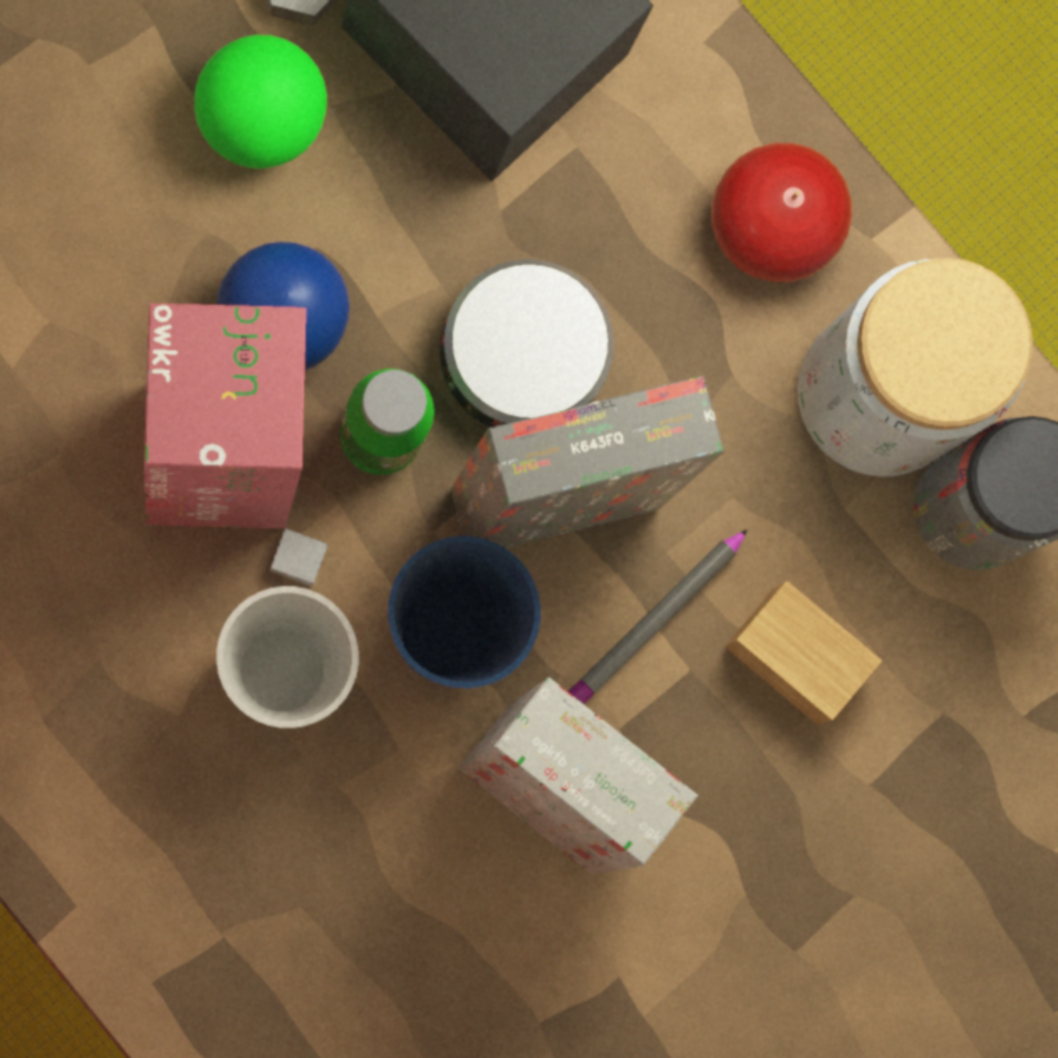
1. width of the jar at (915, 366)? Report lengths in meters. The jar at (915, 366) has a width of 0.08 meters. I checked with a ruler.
0.08
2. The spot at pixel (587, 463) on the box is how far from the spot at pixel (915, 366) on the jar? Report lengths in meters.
0.17
